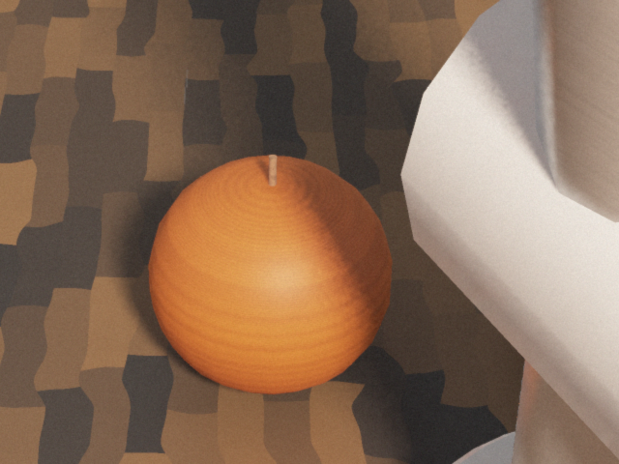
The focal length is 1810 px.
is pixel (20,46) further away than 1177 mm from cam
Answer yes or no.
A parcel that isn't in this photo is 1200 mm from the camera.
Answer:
no
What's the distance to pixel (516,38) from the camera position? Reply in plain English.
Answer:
The distance from the camera to pixel (516,38) is 409 mm.
